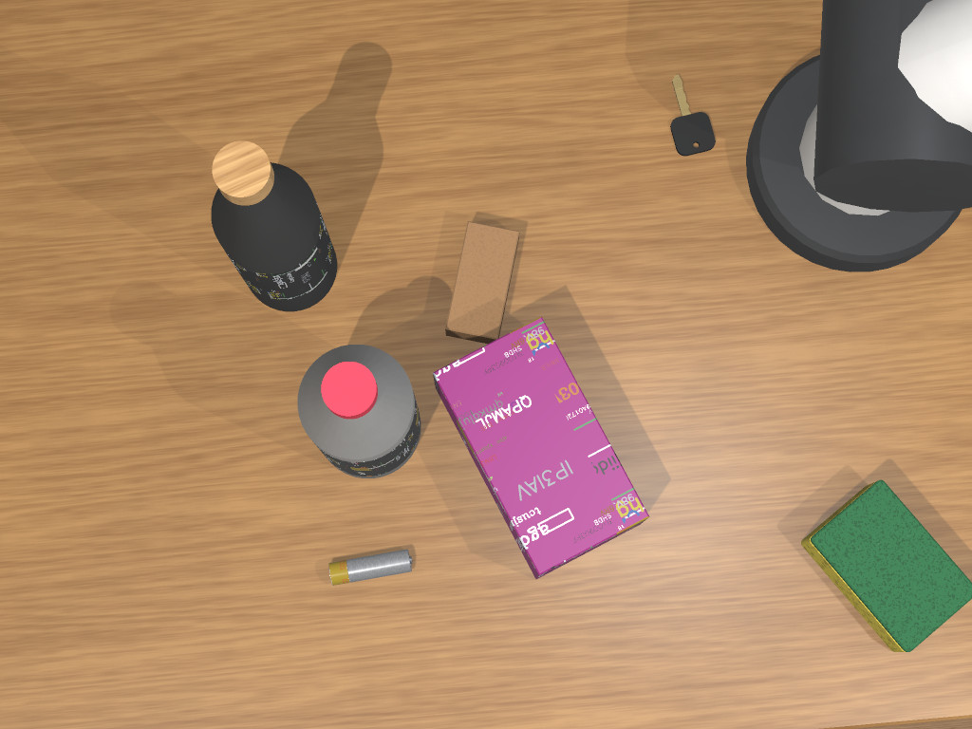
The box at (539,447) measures 7.6 cm across.
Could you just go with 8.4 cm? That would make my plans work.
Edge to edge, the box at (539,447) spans 7.6 cm.
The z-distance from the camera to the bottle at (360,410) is 94.7 cm.
